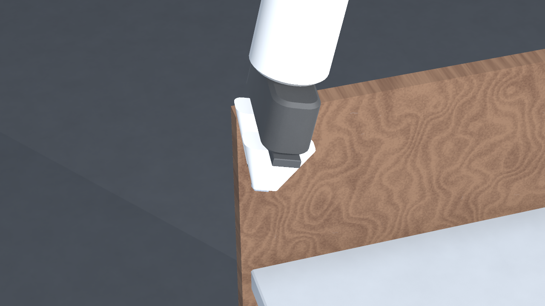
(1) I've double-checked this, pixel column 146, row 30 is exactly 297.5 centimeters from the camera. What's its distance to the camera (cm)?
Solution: 297.5 centimeters
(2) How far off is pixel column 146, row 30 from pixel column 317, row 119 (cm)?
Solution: 190 centimeters
